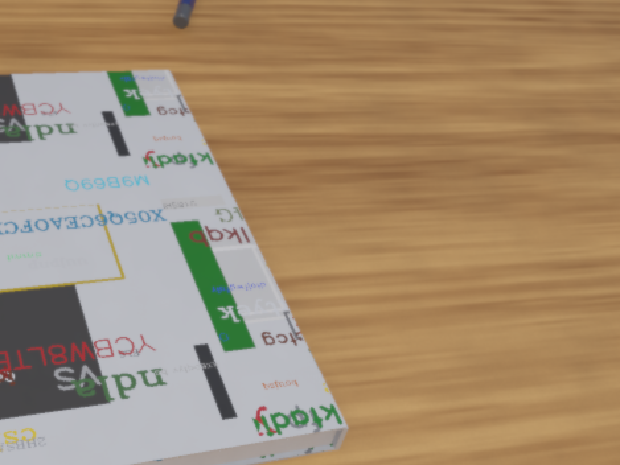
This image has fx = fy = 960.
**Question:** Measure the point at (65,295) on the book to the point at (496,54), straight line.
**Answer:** Roughly 13 in.

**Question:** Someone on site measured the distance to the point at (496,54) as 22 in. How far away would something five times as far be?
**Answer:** That would be 110 in.

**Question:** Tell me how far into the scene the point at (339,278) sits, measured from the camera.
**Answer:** The camera is 15.2 in from the point at (339,278).

